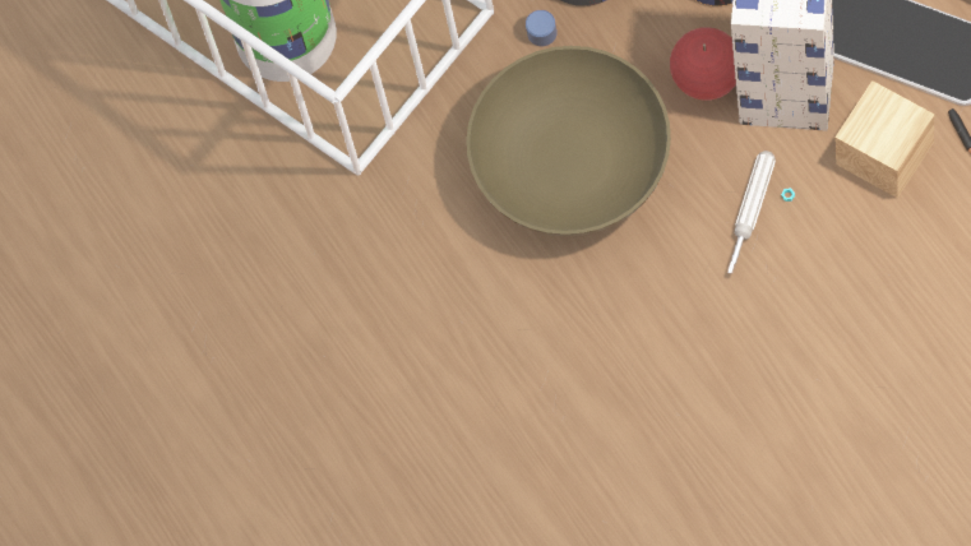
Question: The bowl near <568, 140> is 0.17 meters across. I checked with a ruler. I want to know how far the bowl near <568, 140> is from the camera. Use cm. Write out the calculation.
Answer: Actual size = 17.0 cm, as given
Edge pixels: (467, 140), (670, 140)
Size in the image = 670 - 467 = 203 px
Focal length ~ 4250 px
Depth = focal length * actual size / size in the image = 4250 * 17.0 / 203 = 355.9 cm
